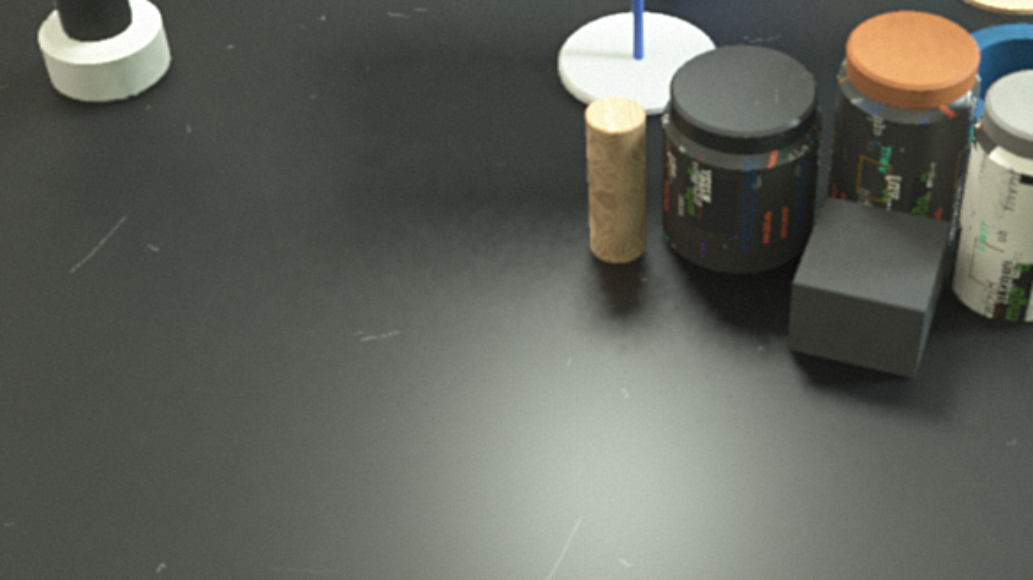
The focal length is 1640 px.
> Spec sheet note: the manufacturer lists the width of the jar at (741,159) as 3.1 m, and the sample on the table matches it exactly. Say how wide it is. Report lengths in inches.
About 3.1 inches, going by the photo. Is 3.1 m a typo?
